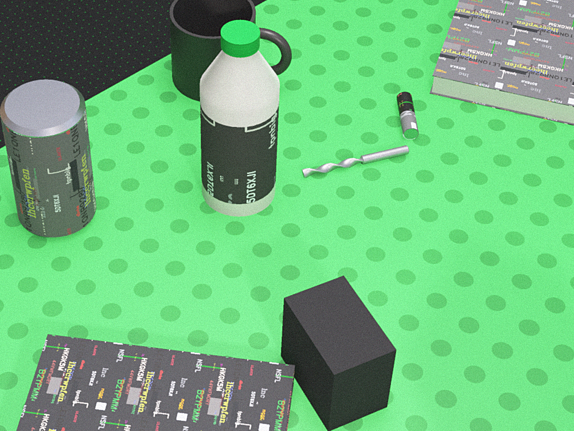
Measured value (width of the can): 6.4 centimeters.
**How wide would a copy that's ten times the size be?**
64 centimeters

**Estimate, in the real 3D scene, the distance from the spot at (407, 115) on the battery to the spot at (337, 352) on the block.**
32.1 centimeters

